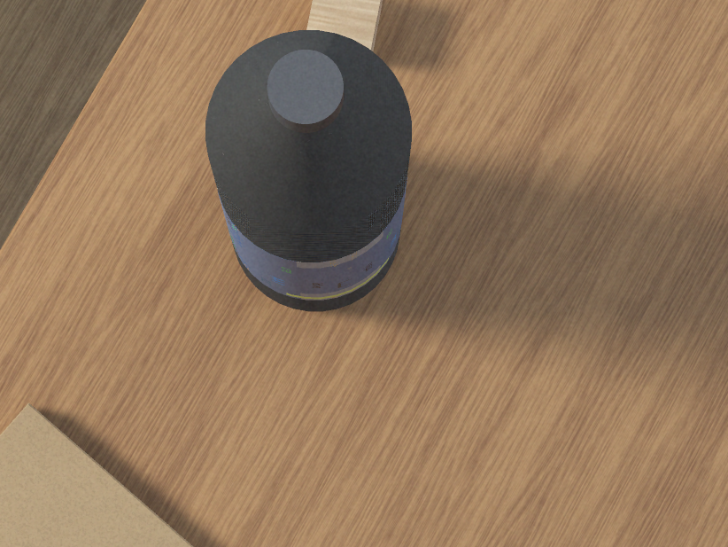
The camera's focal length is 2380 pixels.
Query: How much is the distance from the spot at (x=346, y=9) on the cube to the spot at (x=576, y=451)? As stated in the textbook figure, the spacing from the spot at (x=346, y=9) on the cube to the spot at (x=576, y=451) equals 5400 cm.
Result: 5400 cm can't be right. It looks like about 25.6 cm.
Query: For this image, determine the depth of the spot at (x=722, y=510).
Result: 122 cm
